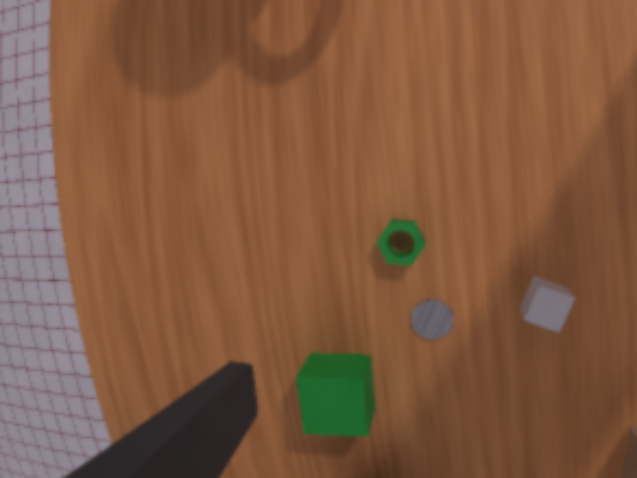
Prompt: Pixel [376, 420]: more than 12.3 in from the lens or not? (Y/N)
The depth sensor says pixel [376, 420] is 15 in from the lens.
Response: Y.

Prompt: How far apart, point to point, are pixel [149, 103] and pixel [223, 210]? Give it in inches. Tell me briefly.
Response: As the crow flies, pixel [149, 103] to pixel [223, 210] is 3.6 in.

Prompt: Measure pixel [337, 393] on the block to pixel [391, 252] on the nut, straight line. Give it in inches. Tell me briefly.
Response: Pixel [337, 393] on the block and pixel [391, 252] on the nut are 3.7 in apart.

